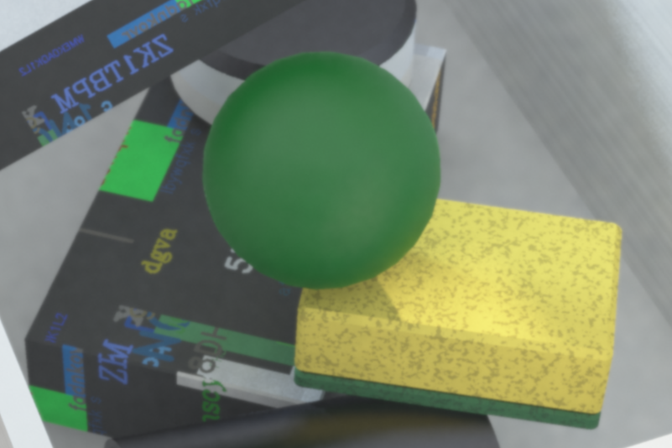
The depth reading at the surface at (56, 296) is 66.9 cm.
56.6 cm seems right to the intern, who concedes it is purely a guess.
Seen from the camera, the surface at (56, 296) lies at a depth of 66.9 cm.
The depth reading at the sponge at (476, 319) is 60.3 cm.
